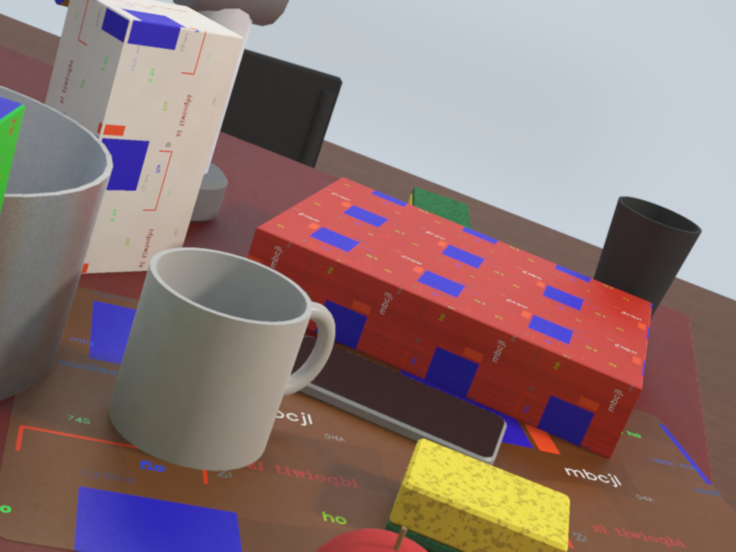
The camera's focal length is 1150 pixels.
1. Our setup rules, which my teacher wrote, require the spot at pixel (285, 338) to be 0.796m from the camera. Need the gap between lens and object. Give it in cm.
57.3 cm
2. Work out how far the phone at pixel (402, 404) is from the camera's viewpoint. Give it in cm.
71.1 cm
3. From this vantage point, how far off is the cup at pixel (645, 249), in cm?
93.8 cm
